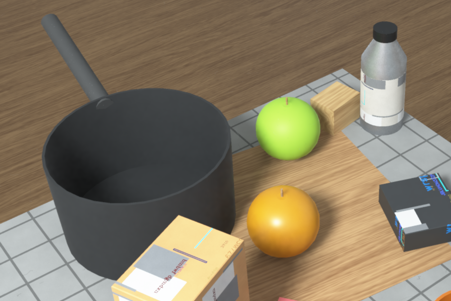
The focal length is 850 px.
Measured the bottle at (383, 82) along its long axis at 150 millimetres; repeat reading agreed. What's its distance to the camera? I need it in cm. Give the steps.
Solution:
Physical size ≈ 15.0 cm (given)
Opposite edges: (381, 135), (385, 21)
Apparent size = √((385 - 381)² + (135 - 21)²) = 114 px
Distance = focal length × physical size / apparent size = 850 × 15.0 / 114 = 111.8 cm
